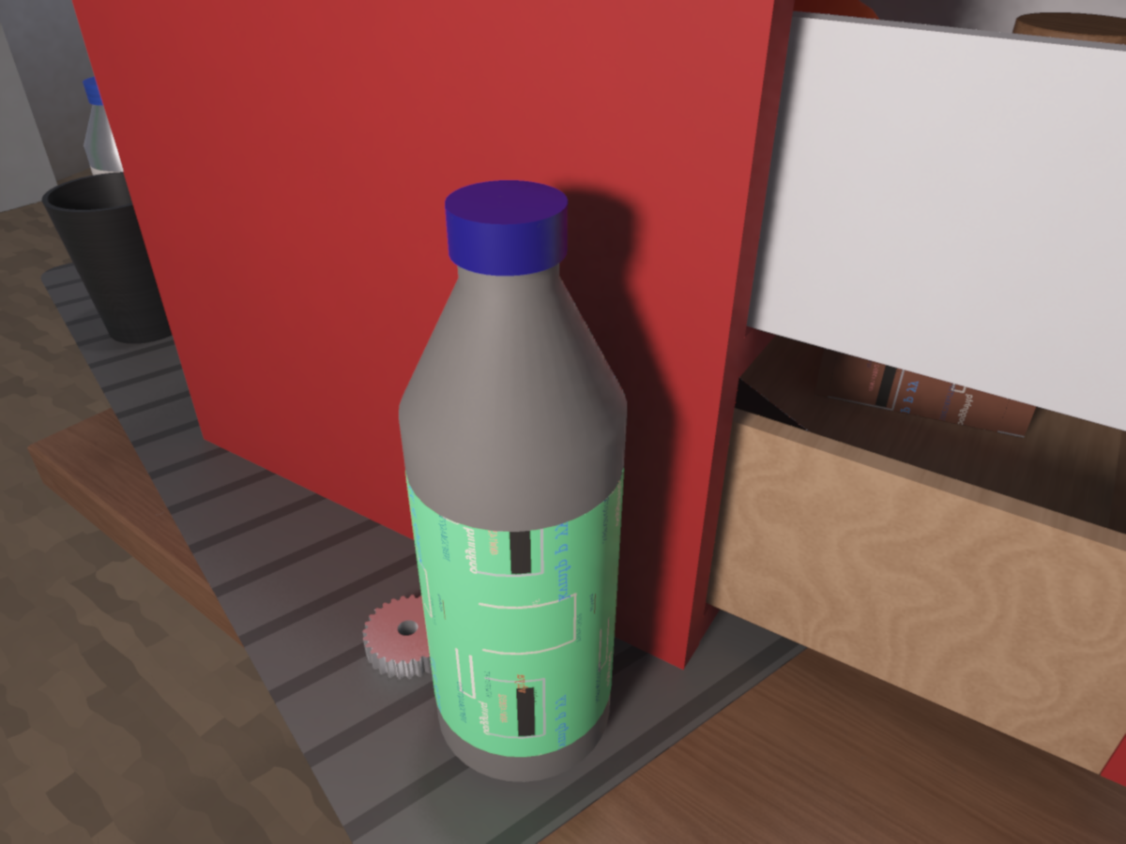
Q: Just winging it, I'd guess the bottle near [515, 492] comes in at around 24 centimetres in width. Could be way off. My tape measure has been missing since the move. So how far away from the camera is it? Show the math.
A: Actual size ≈ 6.1 cm
Endpoints: (406, 481), (622, 481)
Size in the image = 622 − 406 = 216 px
Focal length ≈ 840 px
Depth = focal length × actual size / size in the image = 840 × 6.1 / 216 = 23.7 cm
